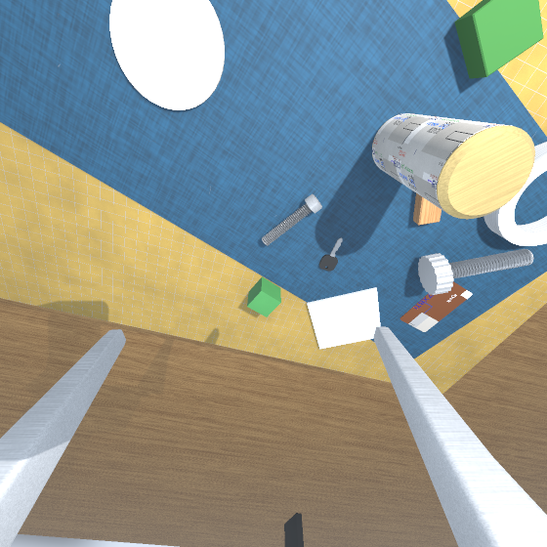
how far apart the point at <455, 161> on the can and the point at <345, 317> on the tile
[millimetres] 270 mm
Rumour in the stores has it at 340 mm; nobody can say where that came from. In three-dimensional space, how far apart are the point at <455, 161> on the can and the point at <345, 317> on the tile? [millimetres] Around 270 mm.
